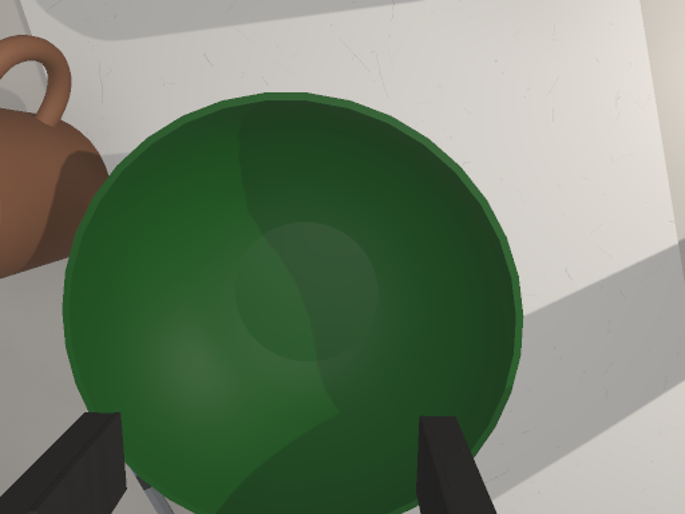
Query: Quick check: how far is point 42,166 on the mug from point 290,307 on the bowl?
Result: 13.4 cm
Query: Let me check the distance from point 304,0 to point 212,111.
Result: 9.7 cm
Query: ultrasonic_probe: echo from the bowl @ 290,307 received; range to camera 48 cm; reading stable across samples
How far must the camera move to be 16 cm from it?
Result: 32 cm
